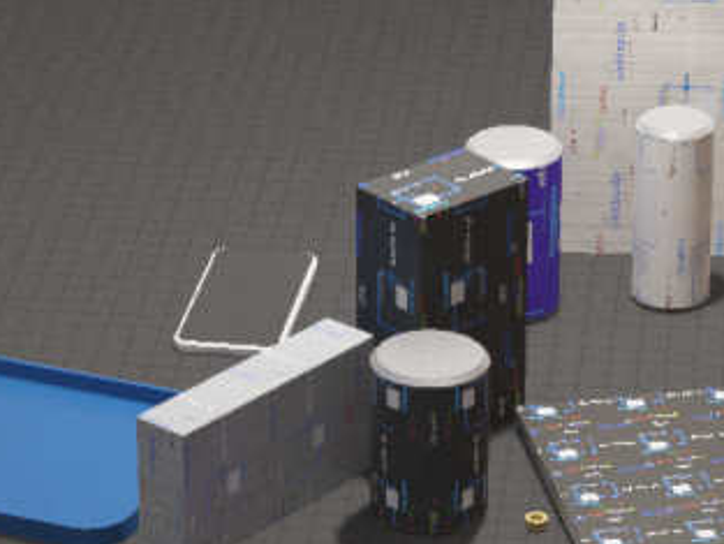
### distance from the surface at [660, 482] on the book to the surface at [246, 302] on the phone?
Approx. 0.38 m

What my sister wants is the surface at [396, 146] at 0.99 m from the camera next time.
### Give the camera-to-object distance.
Approx. 3.31 m

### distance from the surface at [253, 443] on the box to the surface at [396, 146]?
Approx. 0.6 m

